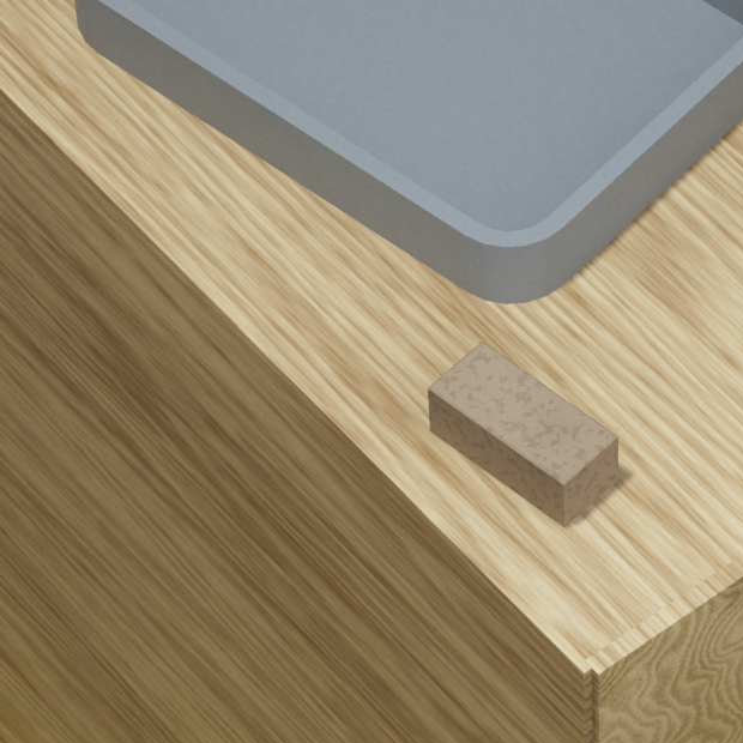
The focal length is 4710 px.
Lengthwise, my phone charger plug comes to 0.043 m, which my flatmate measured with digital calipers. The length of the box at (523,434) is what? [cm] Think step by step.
Depth ~ 162.4 cm
Endpoints: (442, 376), (603, 490)
Apparent size = sqrt((603 - 442)**2 + (490 - 376)**2) = 197 px
Real size = depth * apparent size / focal length = 162.4 * 197 / 4710 = 6.8 cm
